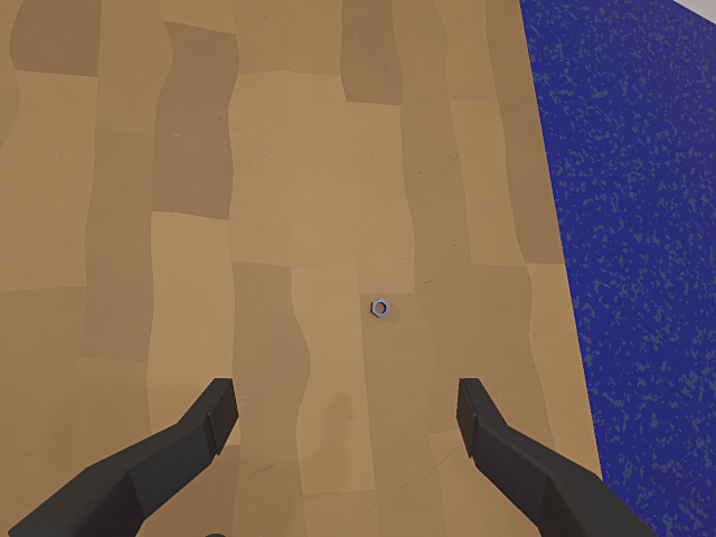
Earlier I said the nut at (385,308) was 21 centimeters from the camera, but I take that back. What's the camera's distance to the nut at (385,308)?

Approximately 20 centimeters.

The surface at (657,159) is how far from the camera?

Approximately 27 centimeters.

